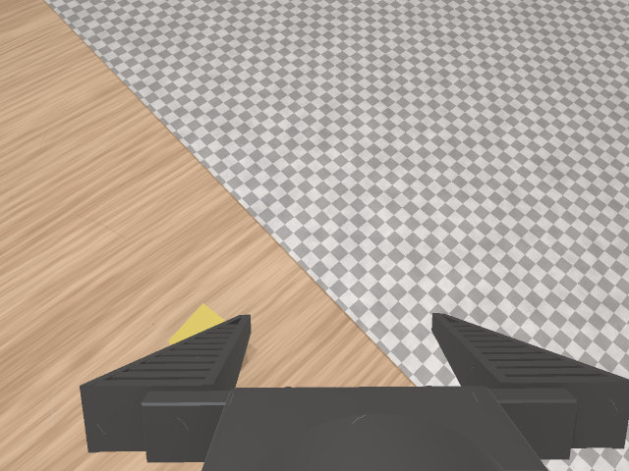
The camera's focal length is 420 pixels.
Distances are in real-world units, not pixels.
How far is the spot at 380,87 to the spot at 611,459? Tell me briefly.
~117cm
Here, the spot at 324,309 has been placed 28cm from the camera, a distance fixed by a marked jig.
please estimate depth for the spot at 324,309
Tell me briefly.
28cm.
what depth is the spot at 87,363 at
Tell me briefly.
26cm.
